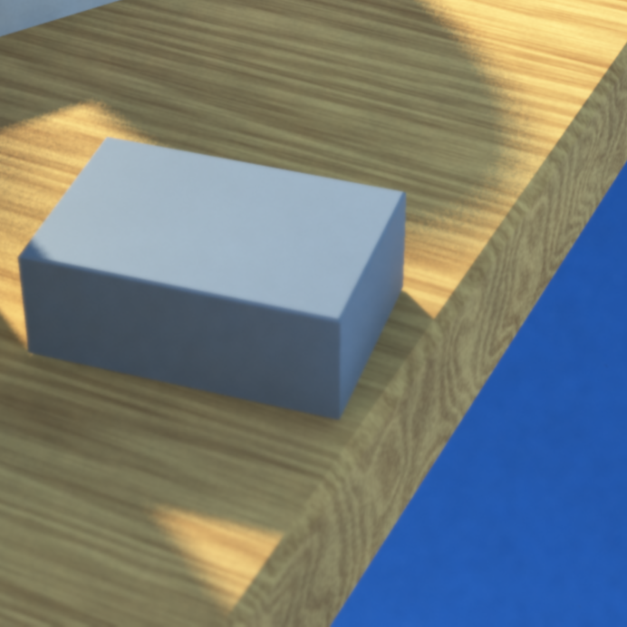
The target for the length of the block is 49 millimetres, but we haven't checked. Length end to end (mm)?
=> I make the block about 55 millimetres.
